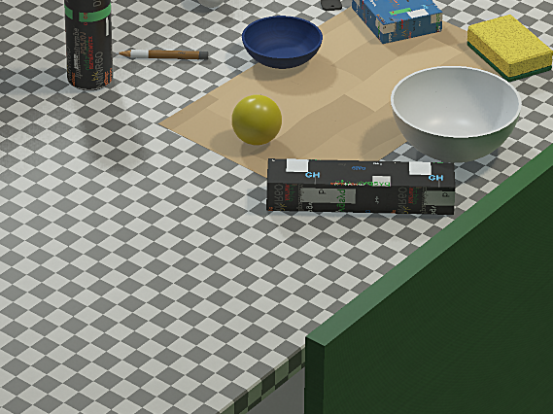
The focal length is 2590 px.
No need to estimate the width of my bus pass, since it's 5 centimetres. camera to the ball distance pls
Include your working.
Physical size: about 5.5 cm
Opposite edges: (231, 120), (281, 120)
Size in pixels = 281 - 231 = 50 px
Distance from the camera = focal length * physical size / size in pixels = 2590 * 5.5 / 50 = 284.9 cm
